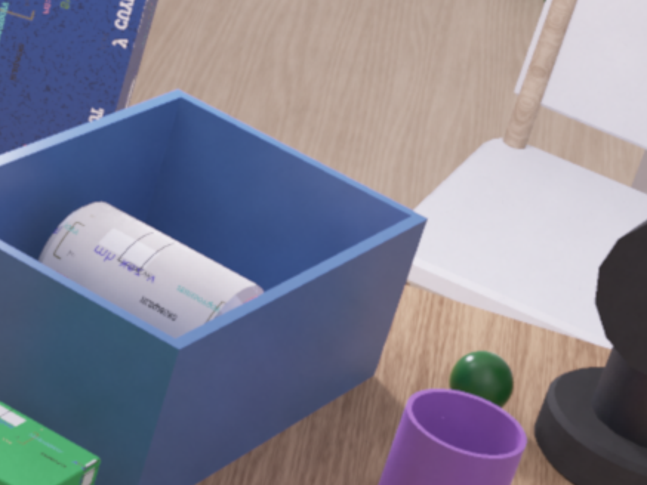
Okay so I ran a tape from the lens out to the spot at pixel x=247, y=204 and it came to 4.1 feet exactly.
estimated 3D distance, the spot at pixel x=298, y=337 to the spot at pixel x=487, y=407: 0.3 feet
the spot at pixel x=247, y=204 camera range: 4.1 feet
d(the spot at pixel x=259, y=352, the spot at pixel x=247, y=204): 0.5 feet
